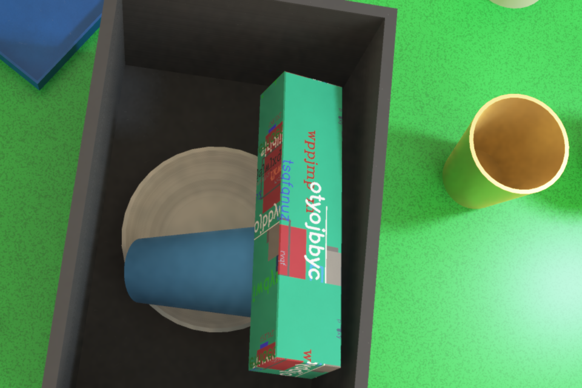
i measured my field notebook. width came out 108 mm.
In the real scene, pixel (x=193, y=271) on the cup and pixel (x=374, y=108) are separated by 170 mm, point to point.
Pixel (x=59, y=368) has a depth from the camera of 585 mm.
